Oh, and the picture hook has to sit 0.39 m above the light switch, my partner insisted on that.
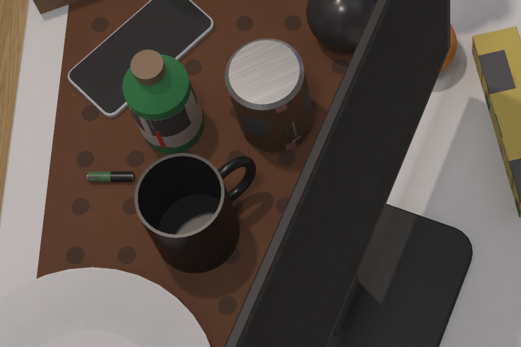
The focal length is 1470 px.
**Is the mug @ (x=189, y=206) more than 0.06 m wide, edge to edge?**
yes

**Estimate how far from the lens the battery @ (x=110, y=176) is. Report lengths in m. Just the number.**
1.43

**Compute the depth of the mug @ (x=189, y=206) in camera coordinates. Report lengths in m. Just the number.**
1.42

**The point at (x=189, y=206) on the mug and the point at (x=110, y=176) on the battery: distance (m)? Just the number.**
0.08

